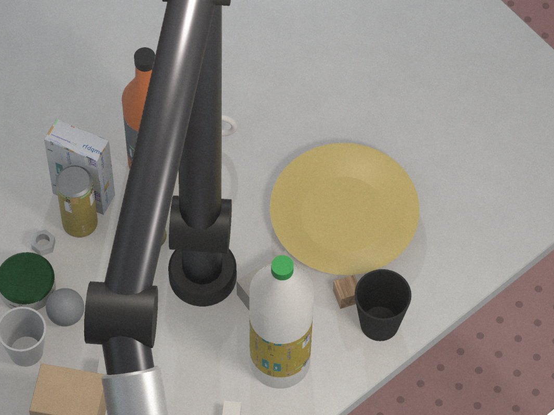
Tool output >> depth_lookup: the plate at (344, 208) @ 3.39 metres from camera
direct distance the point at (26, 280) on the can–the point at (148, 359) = 0.58 metres.
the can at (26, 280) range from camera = 3.29 metres.
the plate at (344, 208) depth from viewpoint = 3.39 metres.
